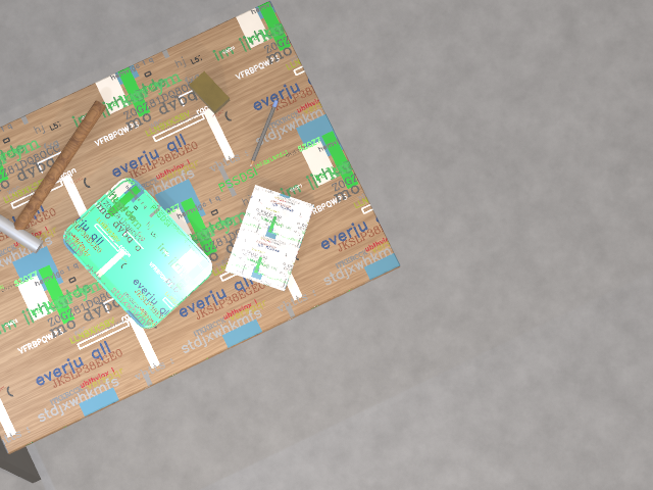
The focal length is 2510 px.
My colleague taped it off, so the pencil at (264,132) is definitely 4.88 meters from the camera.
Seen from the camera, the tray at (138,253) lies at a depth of 4.85 meters.
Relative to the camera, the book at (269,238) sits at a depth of 4.85 meters.
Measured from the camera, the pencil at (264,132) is 4.88 meters away.
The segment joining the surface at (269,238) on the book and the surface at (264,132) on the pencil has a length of 0.21 meters.
